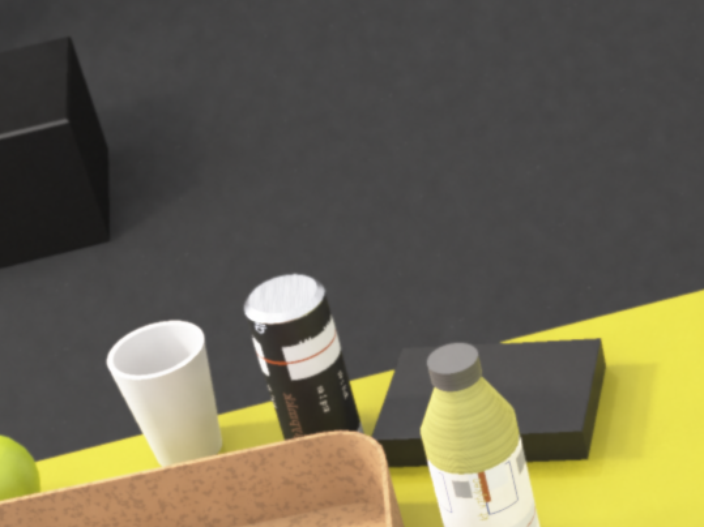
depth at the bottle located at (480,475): 109.5 cm.
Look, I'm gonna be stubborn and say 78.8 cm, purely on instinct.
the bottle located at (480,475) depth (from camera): 109.5 cm.
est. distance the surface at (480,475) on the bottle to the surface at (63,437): 150.4 cm.
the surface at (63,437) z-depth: 252.6 cm.
